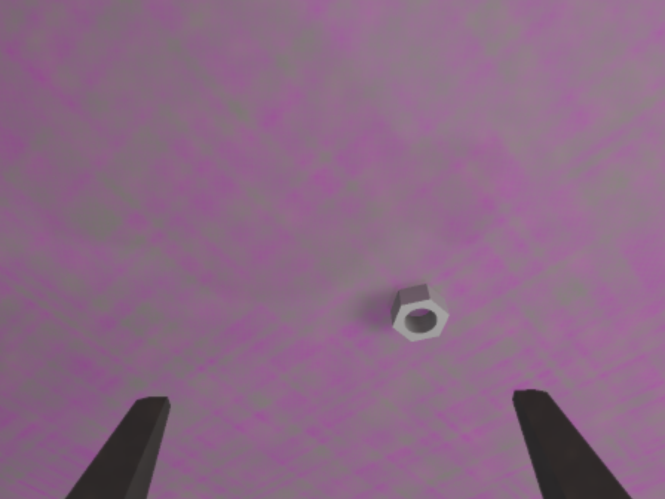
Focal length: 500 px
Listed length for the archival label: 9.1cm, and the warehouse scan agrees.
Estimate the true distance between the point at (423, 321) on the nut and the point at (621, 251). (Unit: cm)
~6.5cm
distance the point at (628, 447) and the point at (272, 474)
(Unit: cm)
Around 15.2cm.
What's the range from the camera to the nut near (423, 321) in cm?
That's 16.8cm.
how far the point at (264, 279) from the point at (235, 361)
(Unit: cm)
~4cm
